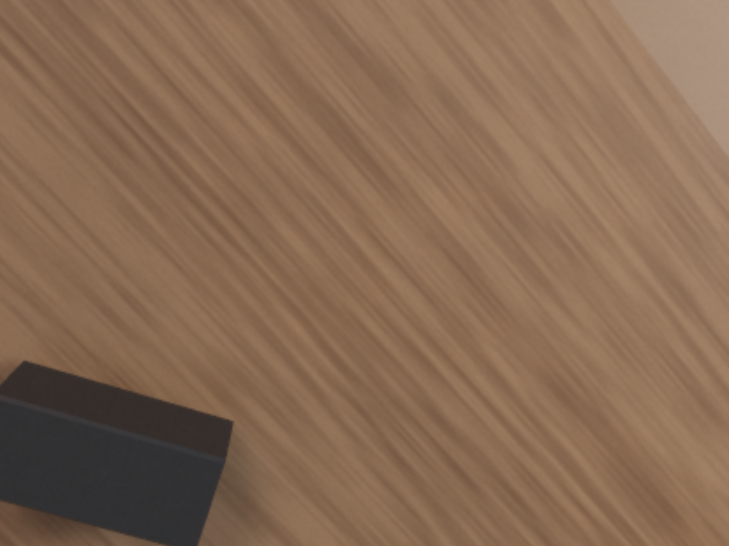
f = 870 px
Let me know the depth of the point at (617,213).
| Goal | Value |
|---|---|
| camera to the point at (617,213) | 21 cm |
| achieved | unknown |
about 20 cm
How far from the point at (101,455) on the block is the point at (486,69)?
about 12 cm
